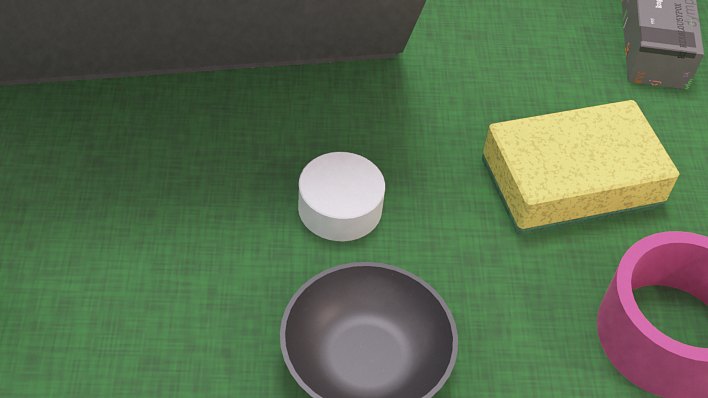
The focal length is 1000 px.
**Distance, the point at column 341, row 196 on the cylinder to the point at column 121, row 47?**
In the real scene, the point at column 341, row 196 on the cylinder and the point at column 121, row 47 are separated by 7.5 in, point to point.

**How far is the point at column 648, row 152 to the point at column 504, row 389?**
The segment joining the point at column 648, row 152 and the point at column 504, row 389 has a length of 8 in.

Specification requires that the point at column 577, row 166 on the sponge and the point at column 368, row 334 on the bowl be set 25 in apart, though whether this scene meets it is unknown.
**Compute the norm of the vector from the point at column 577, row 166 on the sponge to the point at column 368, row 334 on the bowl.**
The distance from the point at column 577, row 166 on the sponge to the point at column 368, row 334 on the bowl is 7.3 in.

